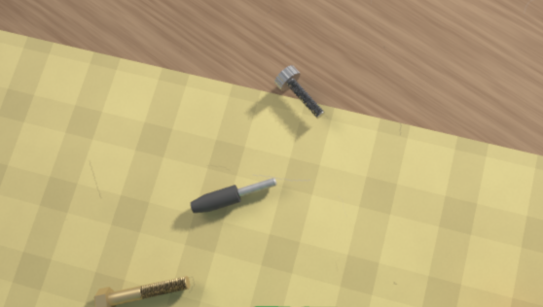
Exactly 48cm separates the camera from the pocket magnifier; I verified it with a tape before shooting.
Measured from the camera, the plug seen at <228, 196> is 21.3cm away.
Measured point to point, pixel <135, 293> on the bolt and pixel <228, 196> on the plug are 5.7cm apart.
